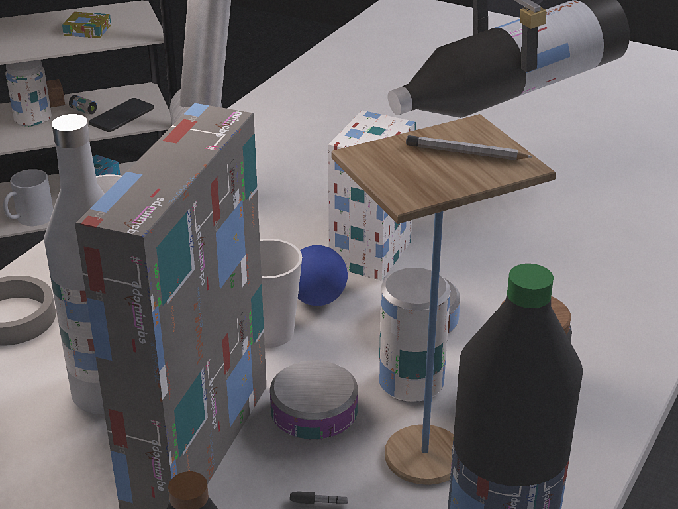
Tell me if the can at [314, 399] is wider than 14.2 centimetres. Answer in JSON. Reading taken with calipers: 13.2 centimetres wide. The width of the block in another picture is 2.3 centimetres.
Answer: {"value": false}
